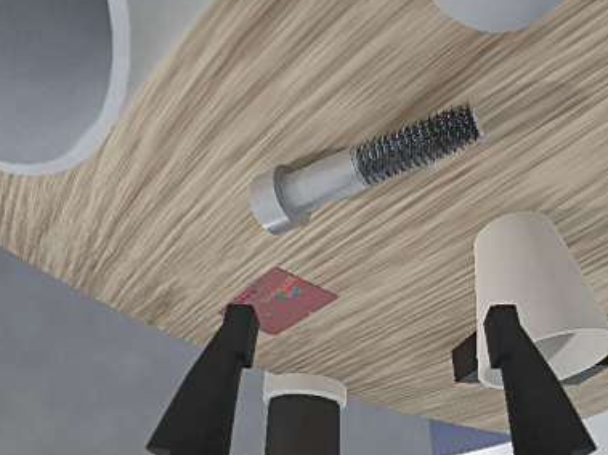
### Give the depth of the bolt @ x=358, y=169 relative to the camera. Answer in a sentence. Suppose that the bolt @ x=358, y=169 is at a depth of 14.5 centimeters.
The bolt @ x=358, y=169 has a depth from the camera of 14.5 centimeters.

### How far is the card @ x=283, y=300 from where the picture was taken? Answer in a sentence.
The camera is separated from the card @ x=283, y=300 by 25.2 centimeters.

